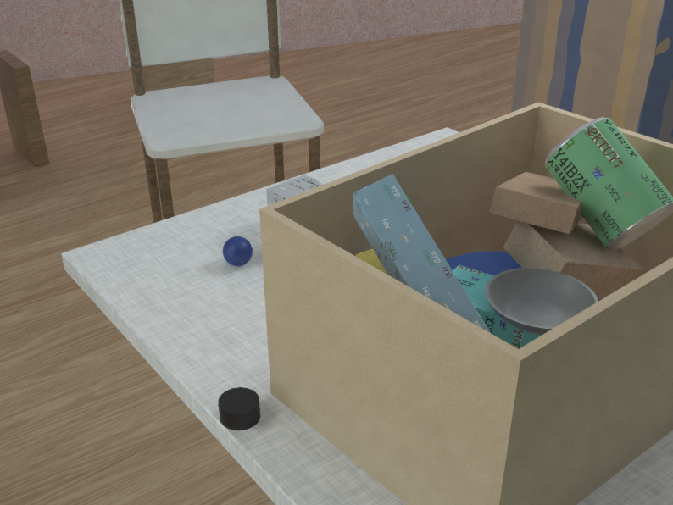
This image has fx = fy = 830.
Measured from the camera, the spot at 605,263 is 803 mm away.
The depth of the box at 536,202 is 790 mm.
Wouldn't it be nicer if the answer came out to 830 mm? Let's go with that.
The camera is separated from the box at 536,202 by 790 mm.
